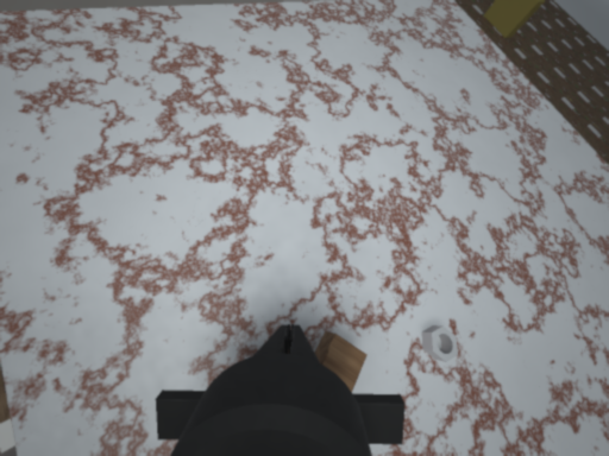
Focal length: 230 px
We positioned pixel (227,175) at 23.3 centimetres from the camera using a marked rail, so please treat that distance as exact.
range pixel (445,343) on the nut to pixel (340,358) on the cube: 11.7 centimetres
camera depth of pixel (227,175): 23.3 centimetres
